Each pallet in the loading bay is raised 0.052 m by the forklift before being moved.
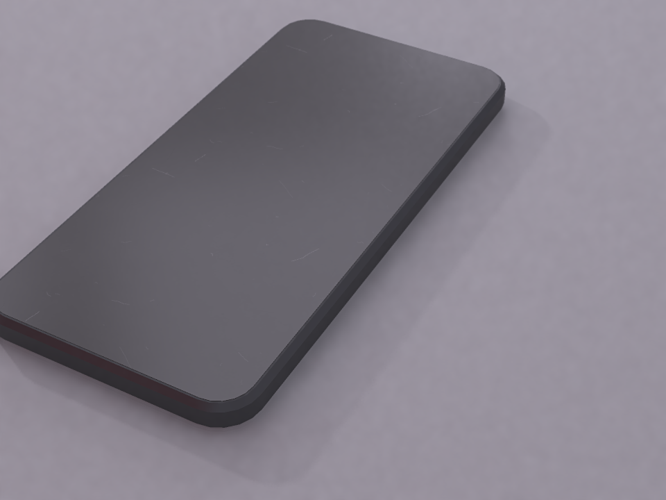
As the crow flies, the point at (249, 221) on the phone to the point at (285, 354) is 0.049 m.
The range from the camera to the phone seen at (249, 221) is 0.331 m.
